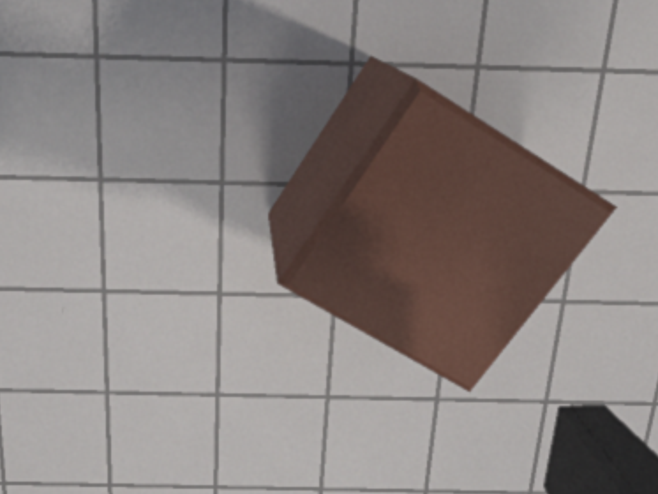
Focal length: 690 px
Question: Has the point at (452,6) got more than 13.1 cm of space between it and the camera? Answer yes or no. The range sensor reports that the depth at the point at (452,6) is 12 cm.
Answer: no

